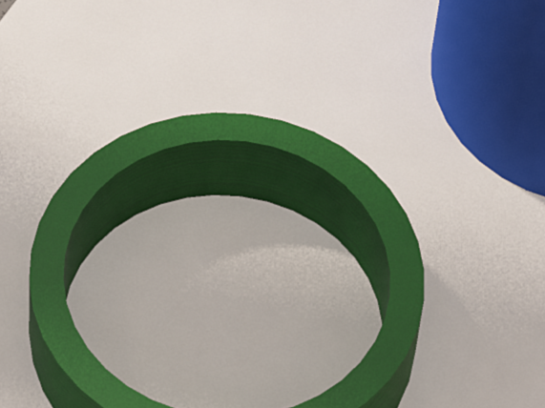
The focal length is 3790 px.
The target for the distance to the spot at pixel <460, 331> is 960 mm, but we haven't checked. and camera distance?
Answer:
Roughly 903 mm from the viewpoint.
